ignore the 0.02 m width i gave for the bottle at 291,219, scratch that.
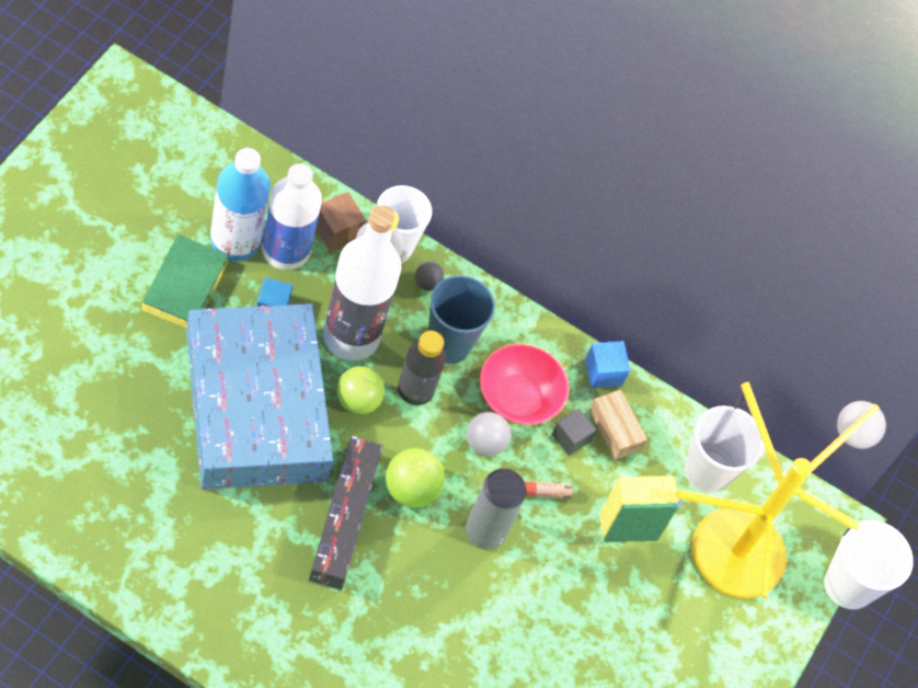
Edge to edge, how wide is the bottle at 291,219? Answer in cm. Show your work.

Depth ≈ 267.5 cm
Opposite edges: (267, 212), (316, 221)
Span in pixels = √((316 - 267)² + (221 - 212)²) = 50 px
Focal length ≈ 2080 px
True span = depth × span in pixels / focal length = 267.5 × 50 / 2080 = 6.4 cm
